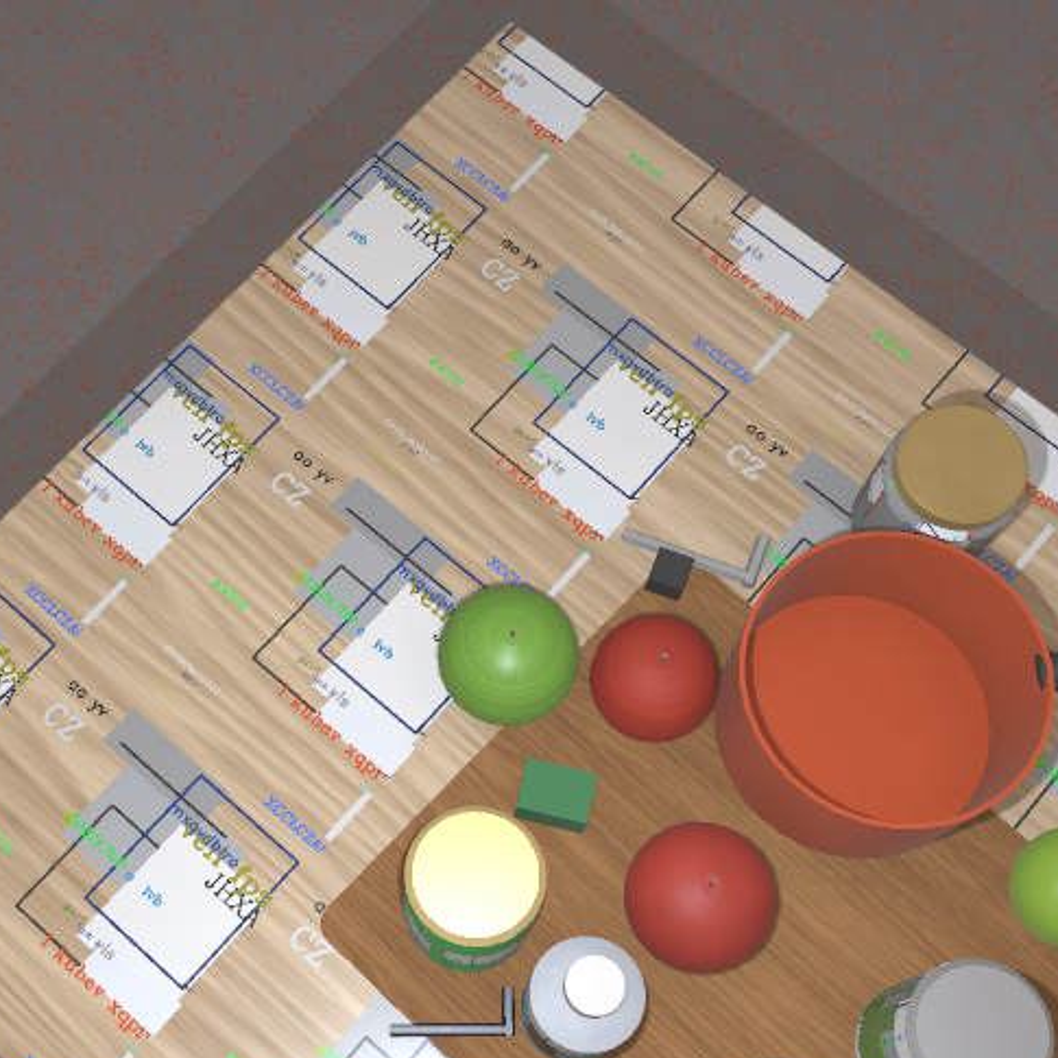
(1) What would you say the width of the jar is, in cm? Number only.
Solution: 8
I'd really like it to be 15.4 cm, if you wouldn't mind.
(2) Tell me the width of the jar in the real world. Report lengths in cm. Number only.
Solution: 8
